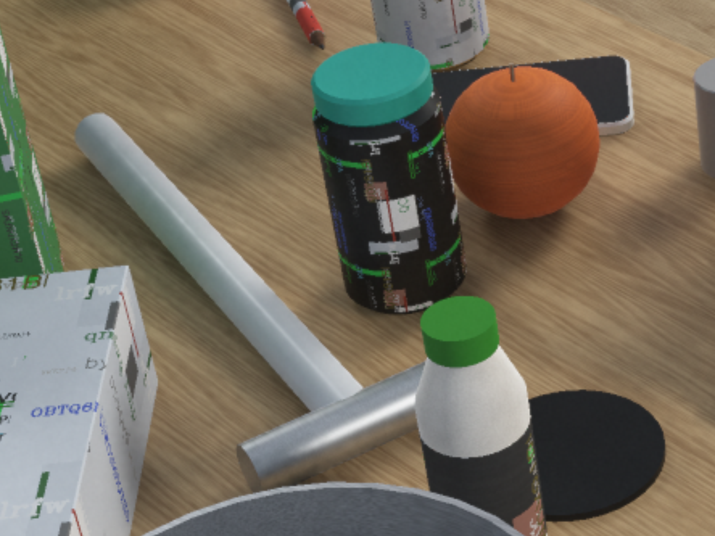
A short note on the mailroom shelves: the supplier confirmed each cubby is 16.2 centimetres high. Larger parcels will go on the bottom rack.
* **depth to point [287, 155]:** 125.4 centimetres
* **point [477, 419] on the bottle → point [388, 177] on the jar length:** 20.5 centimetres
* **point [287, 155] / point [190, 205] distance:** 8.9 centimetres
